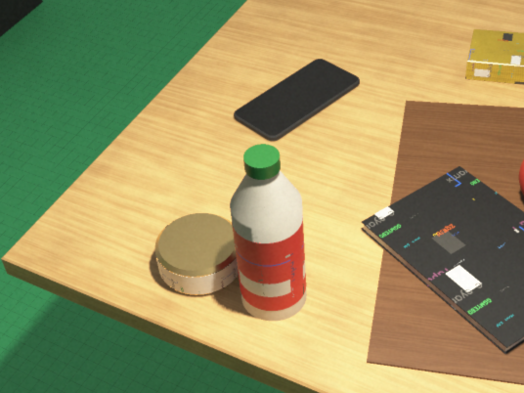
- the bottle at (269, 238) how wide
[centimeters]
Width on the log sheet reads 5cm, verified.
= 5
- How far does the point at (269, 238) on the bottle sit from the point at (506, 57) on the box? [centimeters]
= 38.4
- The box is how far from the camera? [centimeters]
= 85.9
